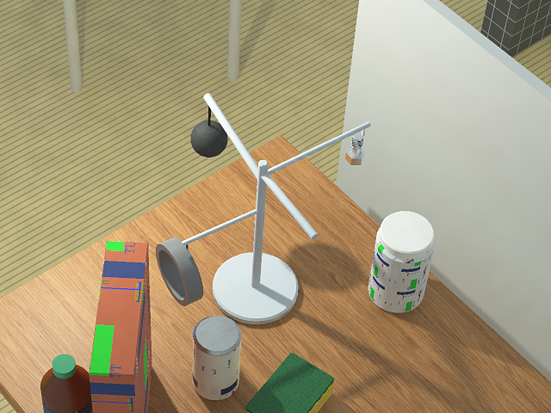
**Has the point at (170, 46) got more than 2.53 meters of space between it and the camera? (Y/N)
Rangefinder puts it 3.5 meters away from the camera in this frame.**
Y

